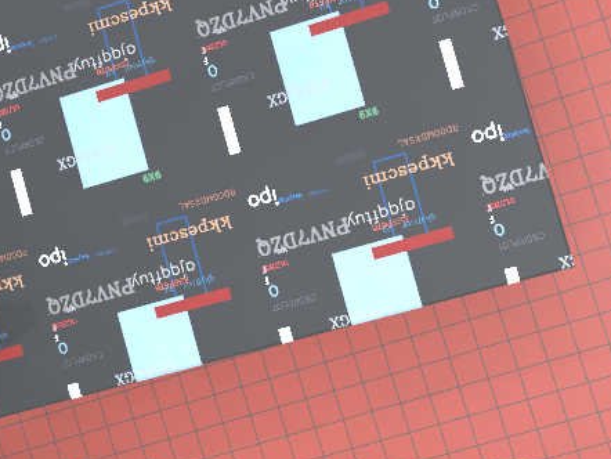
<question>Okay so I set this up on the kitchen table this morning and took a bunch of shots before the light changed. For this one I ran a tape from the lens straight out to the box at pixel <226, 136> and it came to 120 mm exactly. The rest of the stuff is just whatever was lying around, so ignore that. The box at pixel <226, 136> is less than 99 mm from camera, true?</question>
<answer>No.</answer>
